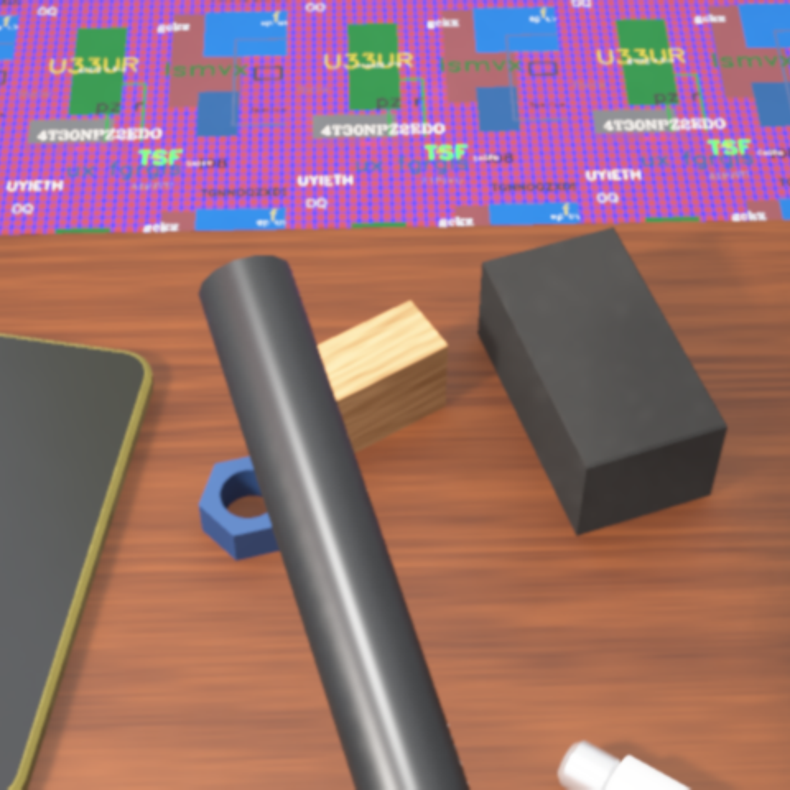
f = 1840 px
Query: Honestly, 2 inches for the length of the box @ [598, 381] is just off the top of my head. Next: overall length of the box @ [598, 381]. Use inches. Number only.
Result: 3.4
